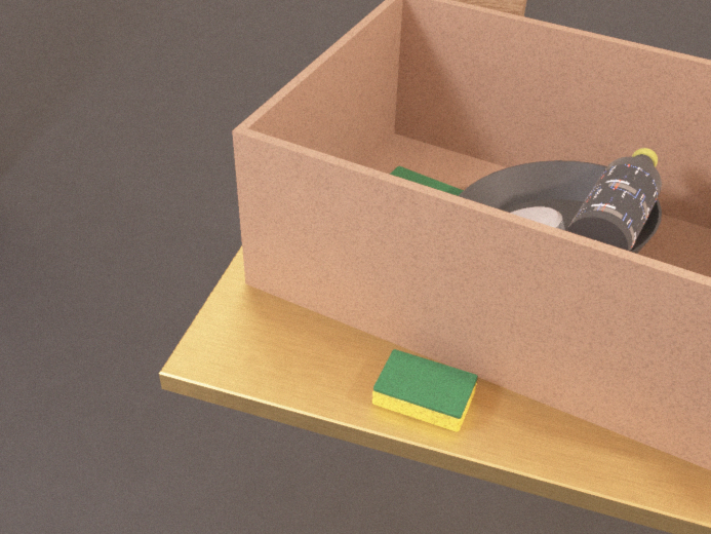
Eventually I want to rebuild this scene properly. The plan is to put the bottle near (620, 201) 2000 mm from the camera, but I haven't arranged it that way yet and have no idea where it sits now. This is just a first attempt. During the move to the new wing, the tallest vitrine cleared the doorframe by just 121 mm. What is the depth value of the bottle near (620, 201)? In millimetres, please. 930 mm
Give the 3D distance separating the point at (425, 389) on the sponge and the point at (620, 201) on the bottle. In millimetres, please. 282 mm
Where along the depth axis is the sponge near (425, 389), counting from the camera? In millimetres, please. 916 mm
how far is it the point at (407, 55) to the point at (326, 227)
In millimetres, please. 399 mm
